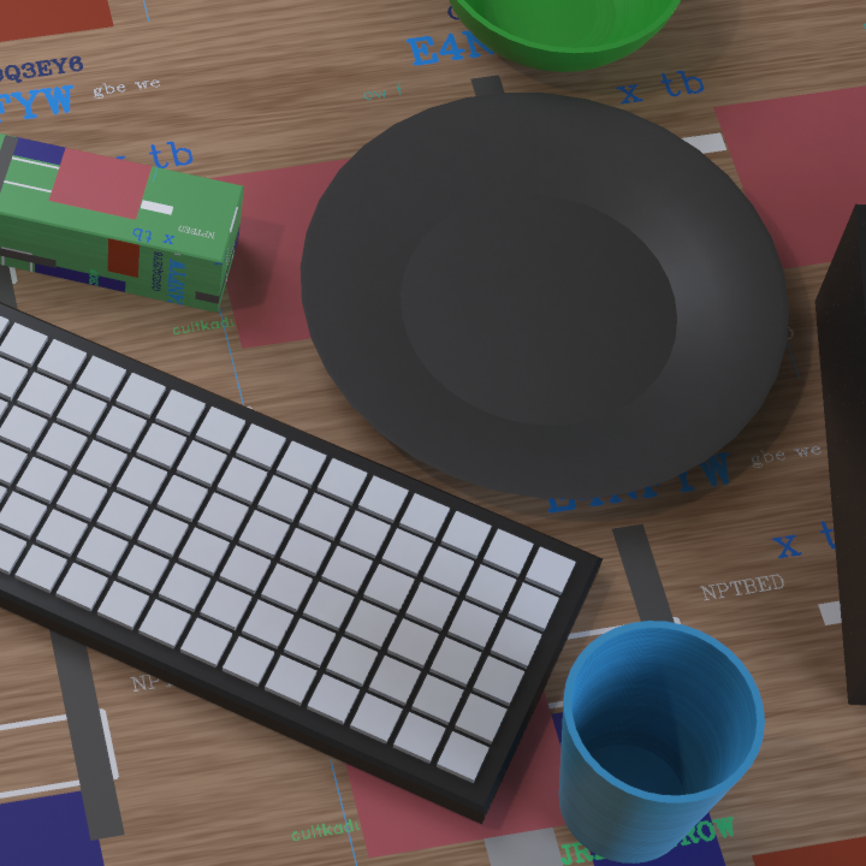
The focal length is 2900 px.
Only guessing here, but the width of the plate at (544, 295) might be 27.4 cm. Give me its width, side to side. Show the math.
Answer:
Depth ≈ 127.6 cm
Endpoints: (302, 295), (787, 295)
Apparent size = 787 - 302 = 485 px
Real size = depth × apparent size / focal length = 127.6 × 485 / 2900 = 21.3 cm
